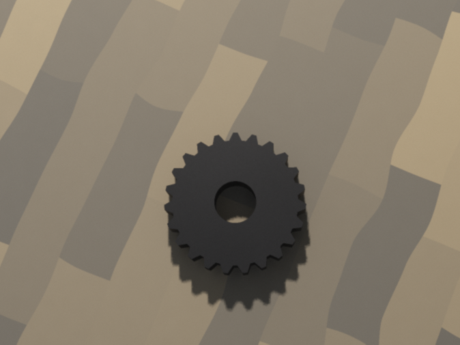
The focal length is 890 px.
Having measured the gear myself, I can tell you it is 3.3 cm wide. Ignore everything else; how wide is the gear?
3.3 cm
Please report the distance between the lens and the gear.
~21.1 cm
